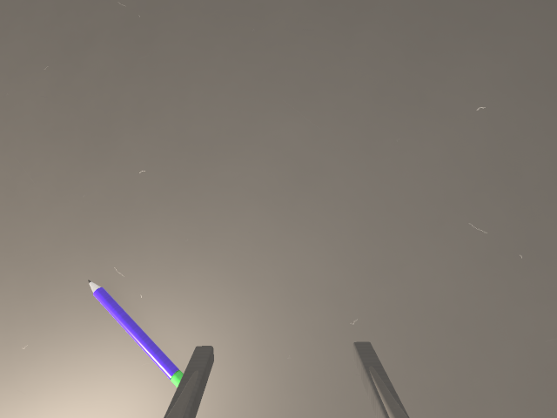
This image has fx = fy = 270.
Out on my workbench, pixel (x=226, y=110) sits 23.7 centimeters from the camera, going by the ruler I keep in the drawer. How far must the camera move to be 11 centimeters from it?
12.7 centimeters

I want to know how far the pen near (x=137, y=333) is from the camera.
20.7 centimeters

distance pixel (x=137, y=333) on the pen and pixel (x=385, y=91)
26.6 centimeters

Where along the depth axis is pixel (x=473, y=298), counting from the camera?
17.6 centimeters

